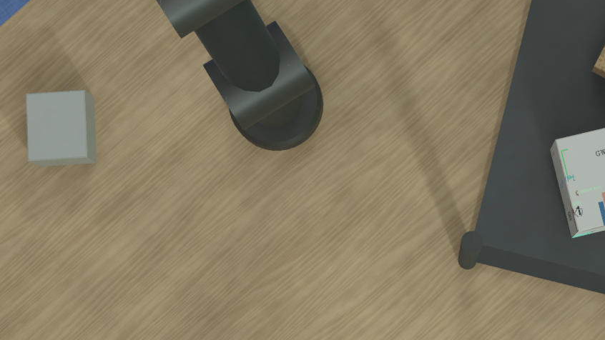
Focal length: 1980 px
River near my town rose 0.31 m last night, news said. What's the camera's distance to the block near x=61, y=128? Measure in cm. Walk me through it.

True size ≈ 5.9 cm
Edges: (26, 129), (94, 127)
Size in the image = √((94 − 26)² + (129 − 127)²) = 68 px
Depth = focal length × true size ÷ size in the image = 1980 × 5.9 ÷ 68 = 171.8 cm
